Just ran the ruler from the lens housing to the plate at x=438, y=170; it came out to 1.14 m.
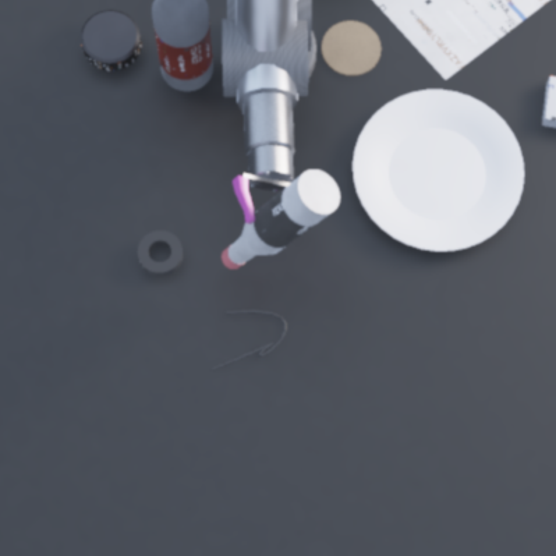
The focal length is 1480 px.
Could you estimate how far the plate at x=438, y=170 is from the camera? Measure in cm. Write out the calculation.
Distance from the camera = 114.0 cm, as given
So the depth is 114.0 cm.
